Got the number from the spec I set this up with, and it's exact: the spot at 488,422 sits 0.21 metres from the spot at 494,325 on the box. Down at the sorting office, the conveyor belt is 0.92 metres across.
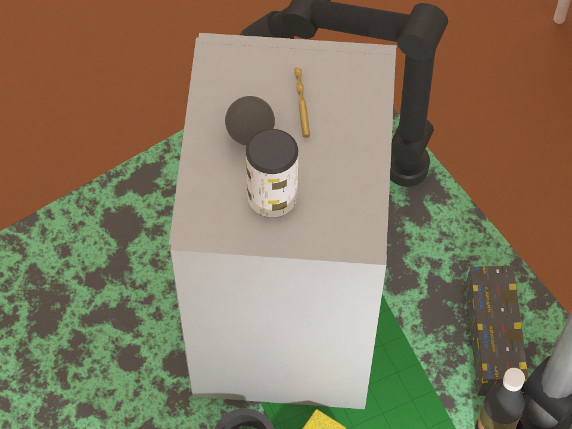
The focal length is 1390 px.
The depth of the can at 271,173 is 2.01 metres.
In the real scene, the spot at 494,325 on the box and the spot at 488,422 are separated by 0.21 metres, point to point.
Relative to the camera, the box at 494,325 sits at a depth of 2.62 metres.
